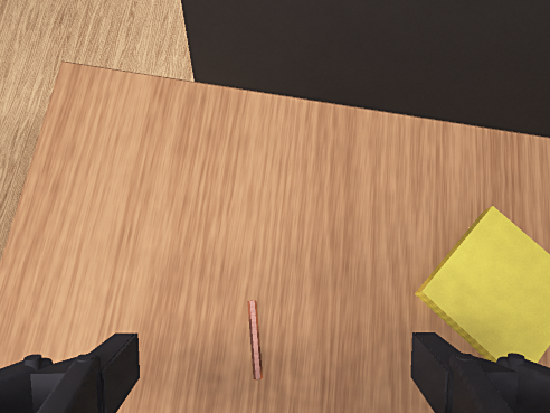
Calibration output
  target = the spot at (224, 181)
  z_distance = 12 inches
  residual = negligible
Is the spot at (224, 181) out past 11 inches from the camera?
Yep.
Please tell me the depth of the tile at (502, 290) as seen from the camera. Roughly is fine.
11 inches.
